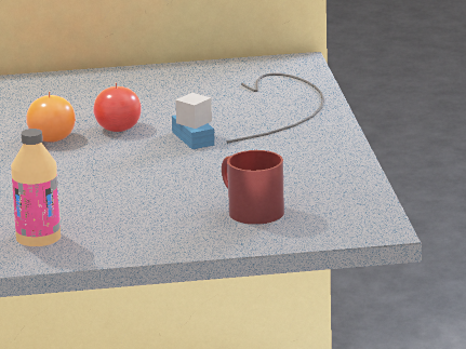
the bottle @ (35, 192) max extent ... 17 cm
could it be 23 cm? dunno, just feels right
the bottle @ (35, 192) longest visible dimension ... 17 cm
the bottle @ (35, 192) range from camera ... 314 cm
